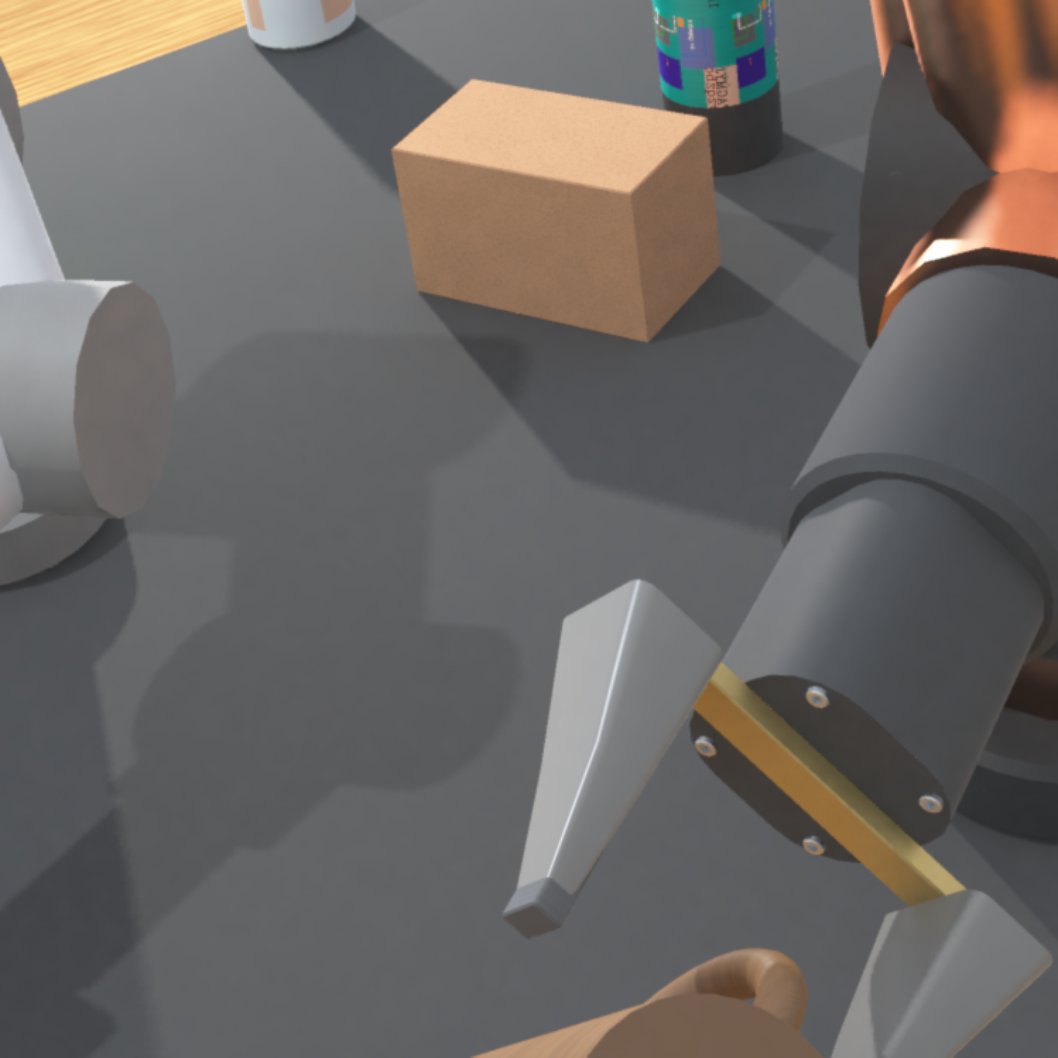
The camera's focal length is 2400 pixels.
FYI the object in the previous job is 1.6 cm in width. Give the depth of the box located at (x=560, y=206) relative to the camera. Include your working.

Real size ~ 10.7 cm
Endpoints: (537, 317), (573, 97)
Size in pixels = sqrt((573 - 537)**2 + (317 - 97)**2) = 223 px
Depth = focal length * real size / size in pixels = 2400 * 10.7 / 223 = 115.2 cm
